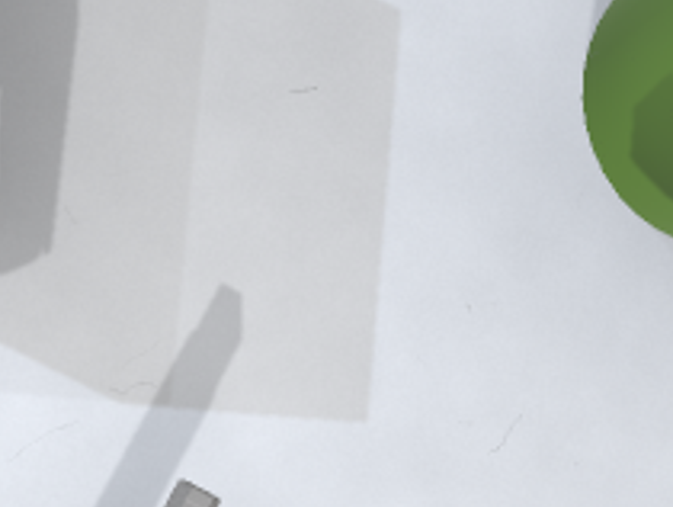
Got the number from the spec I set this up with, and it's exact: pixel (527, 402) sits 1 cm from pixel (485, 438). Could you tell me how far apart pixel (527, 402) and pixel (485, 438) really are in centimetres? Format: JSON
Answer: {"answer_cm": 1}
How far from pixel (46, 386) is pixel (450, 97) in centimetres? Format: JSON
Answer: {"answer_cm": 9}
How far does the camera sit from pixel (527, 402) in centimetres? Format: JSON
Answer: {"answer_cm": 21}
